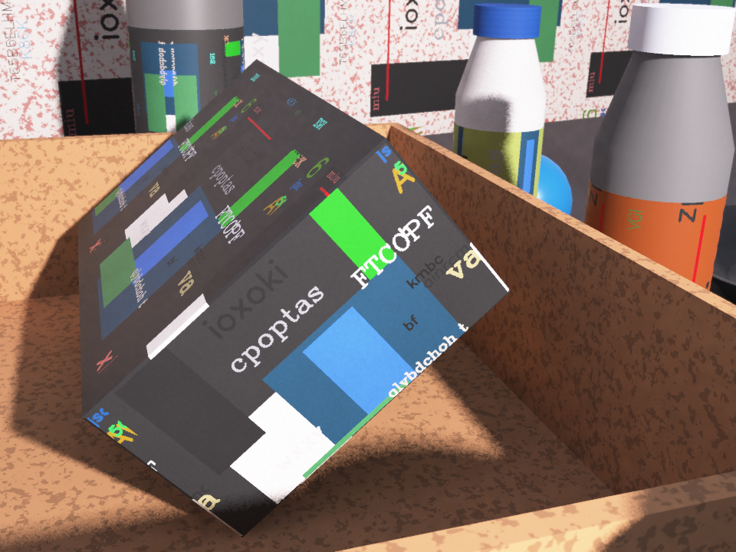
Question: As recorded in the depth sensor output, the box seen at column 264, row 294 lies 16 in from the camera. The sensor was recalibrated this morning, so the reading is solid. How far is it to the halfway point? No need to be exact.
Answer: 8 in

